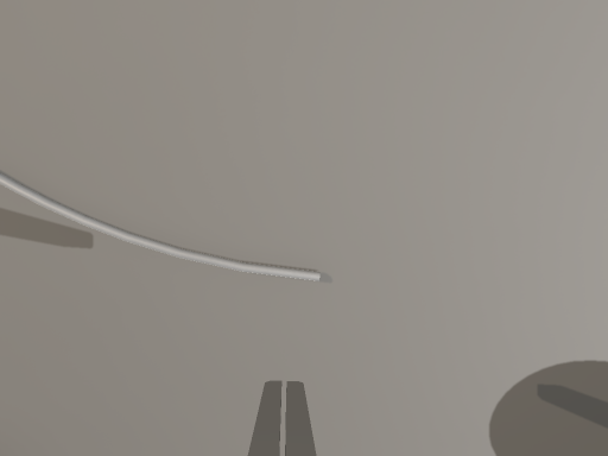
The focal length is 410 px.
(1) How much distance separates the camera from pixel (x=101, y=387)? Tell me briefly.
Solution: It's roughly 186 mm from the lens.
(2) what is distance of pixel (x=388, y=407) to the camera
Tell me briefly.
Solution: Around 178 mm.
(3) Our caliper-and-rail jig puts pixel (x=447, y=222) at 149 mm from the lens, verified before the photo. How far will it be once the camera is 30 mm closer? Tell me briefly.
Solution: Going by the figure you gave, it's 119 mm.
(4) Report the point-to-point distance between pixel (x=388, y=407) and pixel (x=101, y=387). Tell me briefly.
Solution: Straight line: 130 mm.
